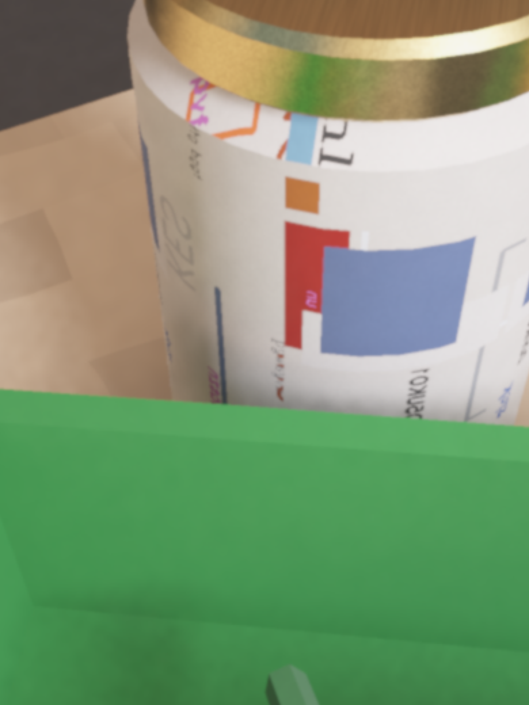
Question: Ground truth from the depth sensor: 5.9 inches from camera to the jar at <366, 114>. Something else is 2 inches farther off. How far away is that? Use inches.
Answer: 7.9 inches.

